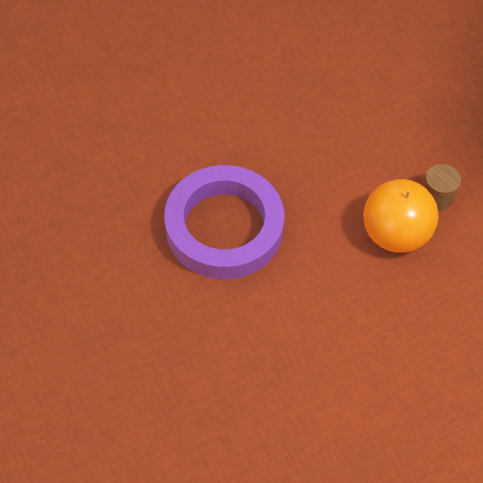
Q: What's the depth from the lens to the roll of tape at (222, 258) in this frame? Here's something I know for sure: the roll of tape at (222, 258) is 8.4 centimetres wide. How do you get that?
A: Physical span ≈ 8.4 cm (given)
Edge pixels: (164, 222), (283, 222)
Span in pixels = 283 - 164 = 119 px
Focal length ≈ 870 px
Depth = focal length * physical span / span in pixels = 870 * 8.4 / 119 = 61.4 cm
